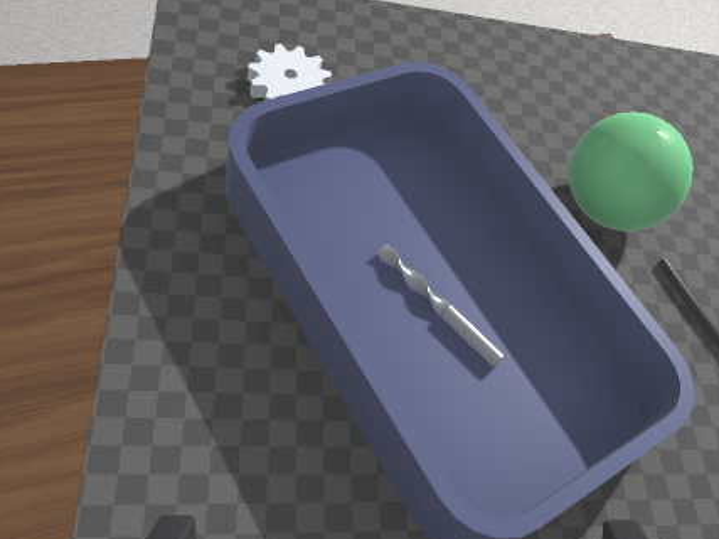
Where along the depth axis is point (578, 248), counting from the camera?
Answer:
~36.7 cm.
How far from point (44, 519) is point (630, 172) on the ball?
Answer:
~31.1 cm.
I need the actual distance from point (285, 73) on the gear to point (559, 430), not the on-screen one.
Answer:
~24.9 cm.
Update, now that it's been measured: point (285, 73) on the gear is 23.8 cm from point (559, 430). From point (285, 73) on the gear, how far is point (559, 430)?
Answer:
23.8 cm.
